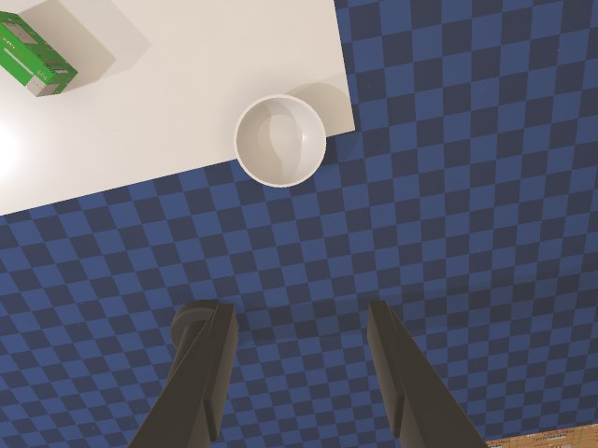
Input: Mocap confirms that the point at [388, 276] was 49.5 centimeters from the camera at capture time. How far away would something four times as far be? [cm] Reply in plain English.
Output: It works out to 198 centimeters.
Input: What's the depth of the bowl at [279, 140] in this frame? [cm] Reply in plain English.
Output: In camera coordinates, the bowl at [279, 140] has a depth of 41.1 centimeters.
